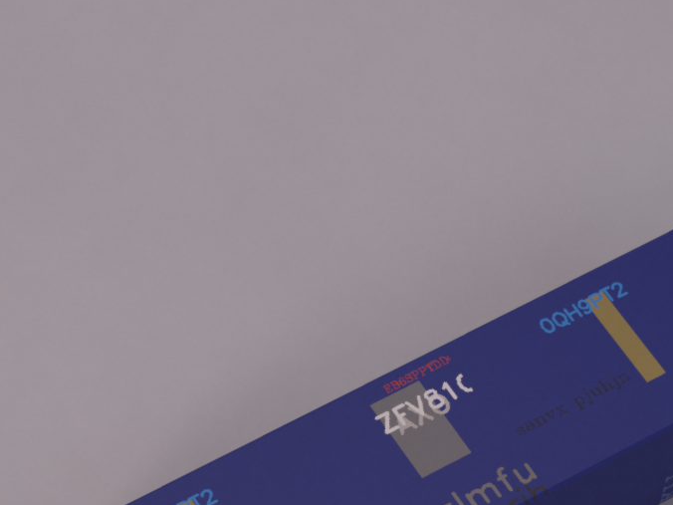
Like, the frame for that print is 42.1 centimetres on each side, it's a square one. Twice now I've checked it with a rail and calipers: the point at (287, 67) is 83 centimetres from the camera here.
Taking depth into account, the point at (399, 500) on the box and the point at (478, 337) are 4.5 centimetres apart.
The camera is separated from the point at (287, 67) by 83 centimetres.
